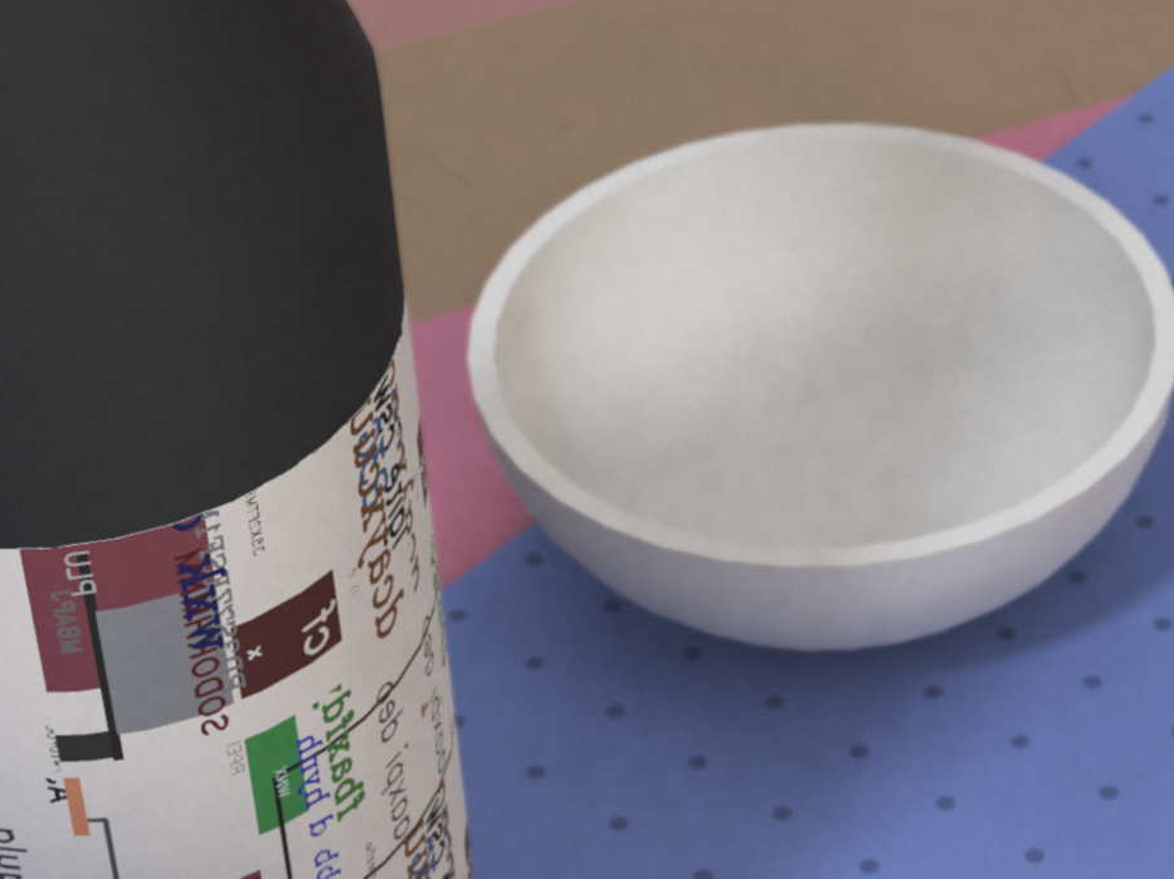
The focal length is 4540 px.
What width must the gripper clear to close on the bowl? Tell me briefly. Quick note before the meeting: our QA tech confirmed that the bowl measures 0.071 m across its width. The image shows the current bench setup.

From what you told me, 0.071 m.

